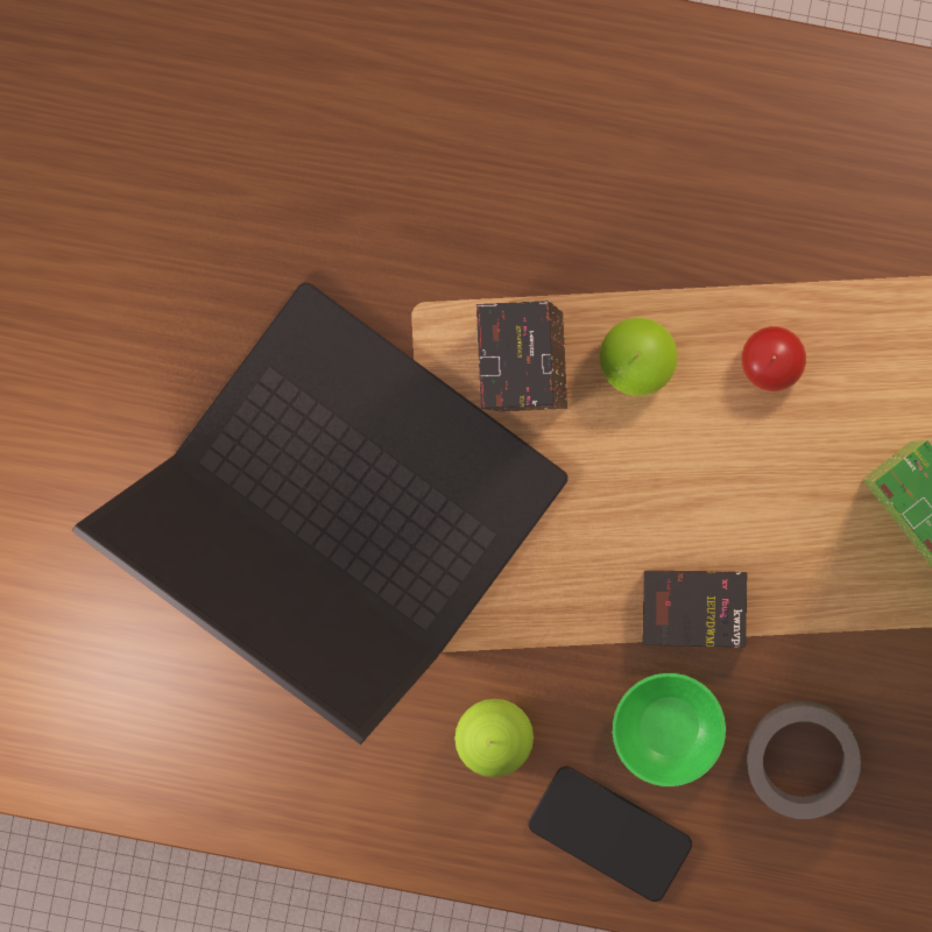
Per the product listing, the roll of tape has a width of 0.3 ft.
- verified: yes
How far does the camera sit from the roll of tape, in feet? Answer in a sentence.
That's 6.4 ft.
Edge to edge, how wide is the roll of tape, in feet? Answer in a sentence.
It's 0.3 ft.
